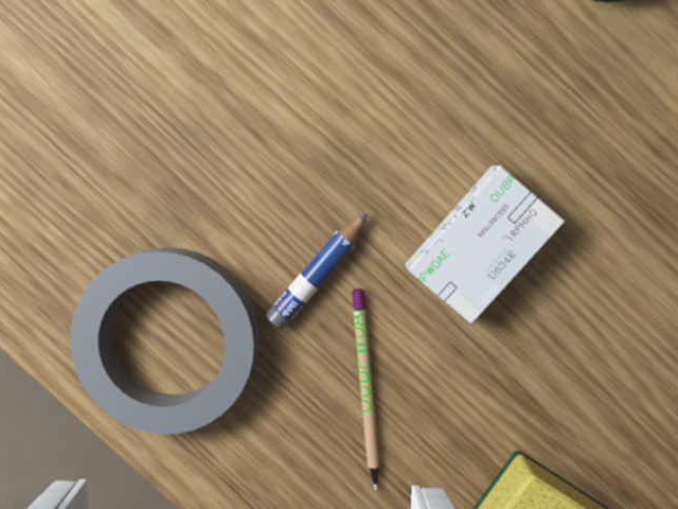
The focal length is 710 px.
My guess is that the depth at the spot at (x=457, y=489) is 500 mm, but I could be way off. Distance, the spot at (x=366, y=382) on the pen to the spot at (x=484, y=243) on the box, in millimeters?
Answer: 109 mm
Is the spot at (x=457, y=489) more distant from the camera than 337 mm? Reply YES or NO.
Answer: YES
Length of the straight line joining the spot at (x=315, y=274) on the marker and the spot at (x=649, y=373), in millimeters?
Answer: 208 mm
